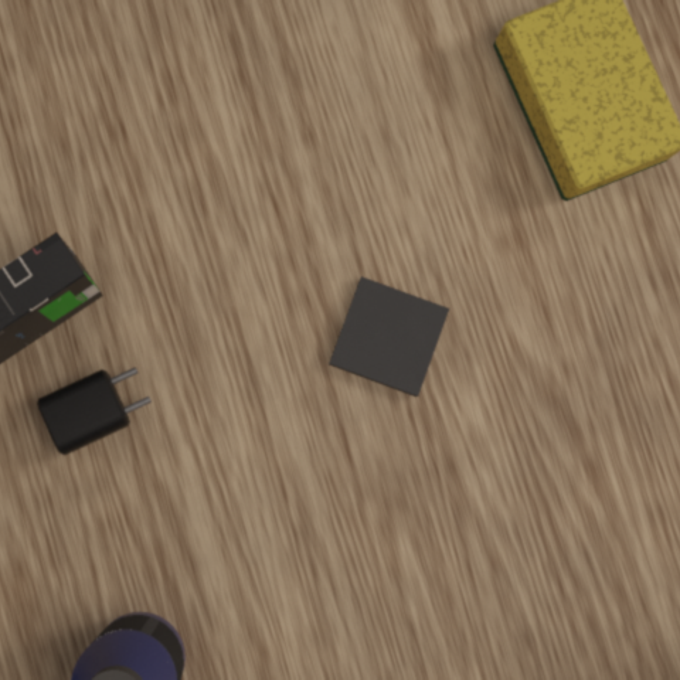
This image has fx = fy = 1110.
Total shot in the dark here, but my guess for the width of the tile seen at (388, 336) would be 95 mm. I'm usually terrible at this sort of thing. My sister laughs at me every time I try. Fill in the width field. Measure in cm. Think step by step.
Depth ≈ 66.0 cm
Edges: (344, 320), (432, 352)
Span in the image = √((432 - 344)² + (352 - 320)²) = 94 px
True span = depth × span in the image / focal length = 66.0 × 94 / 1110 = 5.6 cm
